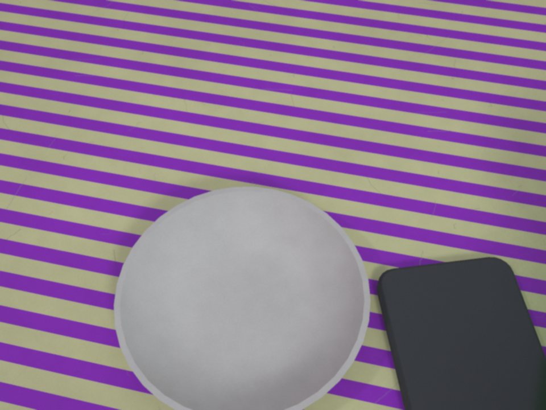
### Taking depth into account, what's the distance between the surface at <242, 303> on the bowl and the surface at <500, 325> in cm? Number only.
13.3

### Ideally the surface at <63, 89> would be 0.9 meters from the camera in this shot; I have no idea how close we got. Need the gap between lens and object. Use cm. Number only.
40.3

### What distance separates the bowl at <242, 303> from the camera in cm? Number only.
31.3

